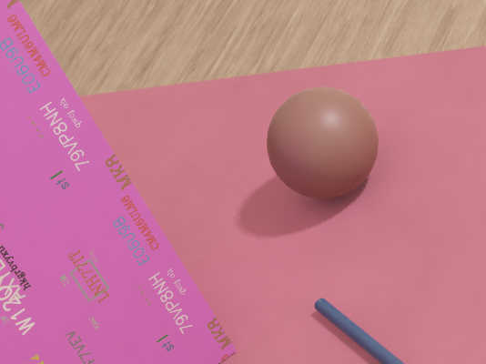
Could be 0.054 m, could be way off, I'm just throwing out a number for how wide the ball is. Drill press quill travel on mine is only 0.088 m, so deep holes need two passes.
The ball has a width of 0.042 m.
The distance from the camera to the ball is 0.707 m.
